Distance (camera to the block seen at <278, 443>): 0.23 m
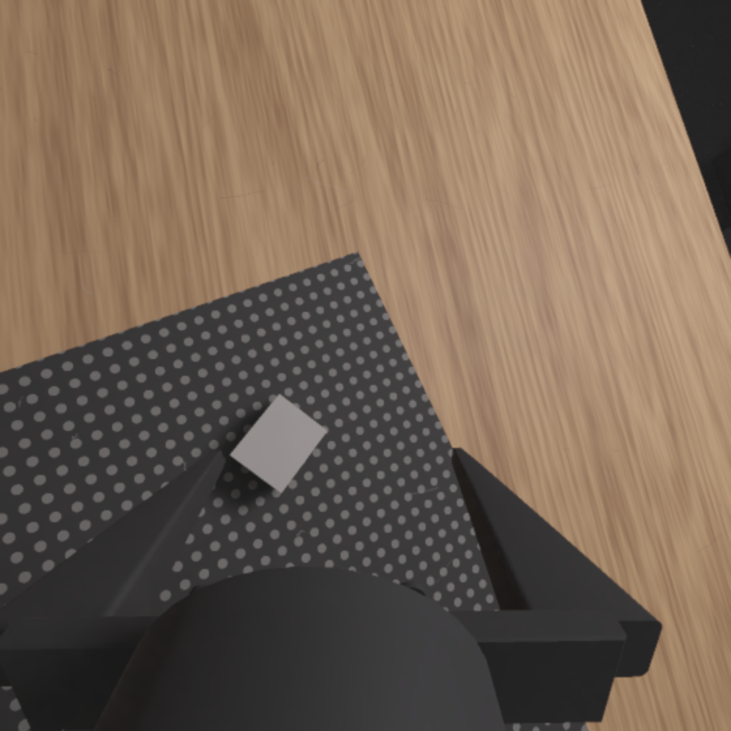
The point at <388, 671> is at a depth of 0.049 m.
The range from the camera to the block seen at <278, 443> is 0.23 m.
